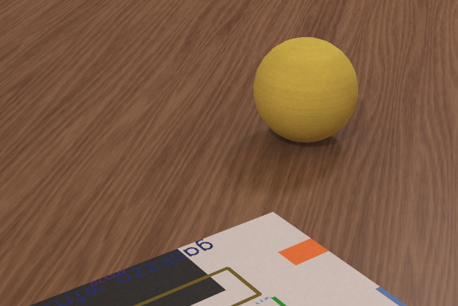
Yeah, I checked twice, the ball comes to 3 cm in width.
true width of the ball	3 cm
